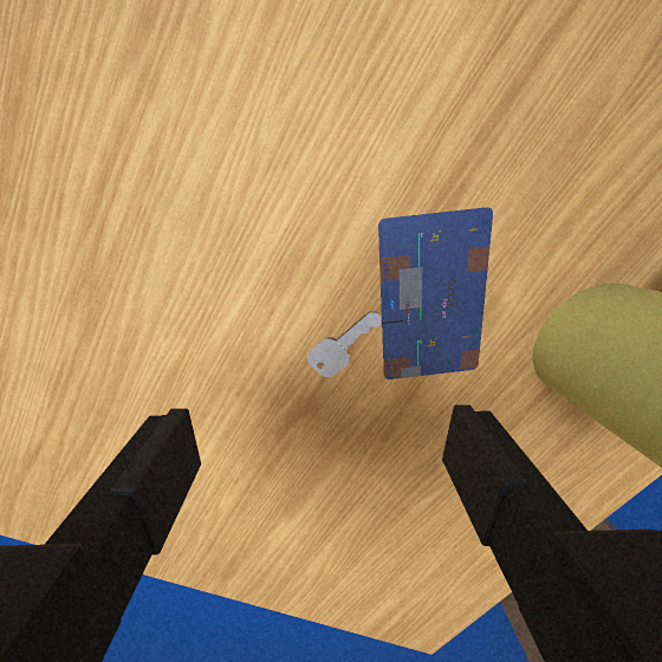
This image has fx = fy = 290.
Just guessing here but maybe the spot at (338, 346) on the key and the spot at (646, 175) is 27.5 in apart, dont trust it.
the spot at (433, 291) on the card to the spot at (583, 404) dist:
3.5 in.
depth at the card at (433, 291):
5.8 in.
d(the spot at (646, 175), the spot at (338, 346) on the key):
6.4 in.
